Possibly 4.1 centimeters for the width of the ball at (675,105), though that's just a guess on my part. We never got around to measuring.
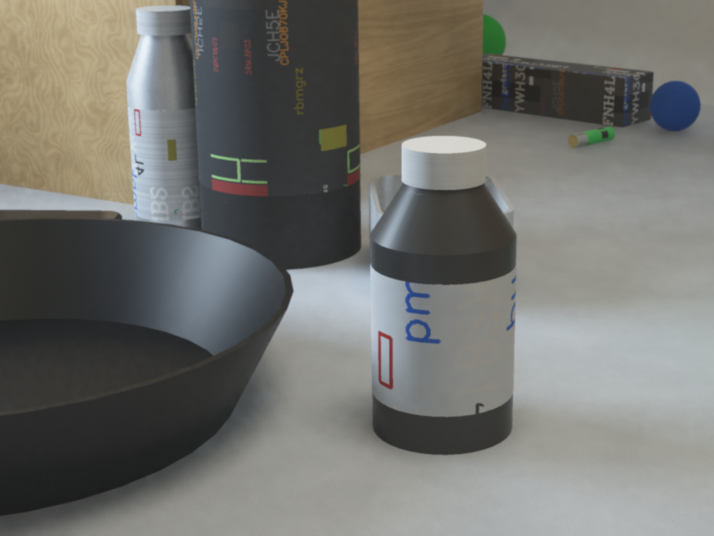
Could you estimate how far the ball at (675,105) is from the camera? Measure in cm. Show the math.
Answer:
True size: about 3.9 cm
Opposite edges: (657, 124), (693, 88)
Size in the image = sqrt((693 - 657)^2 + (124 - 88)^2) = 51 px
Focal length: about 1300 px
Distance = focal length * true size / size in the image = 1300 * 3.9 / 51 = 99.4 cm
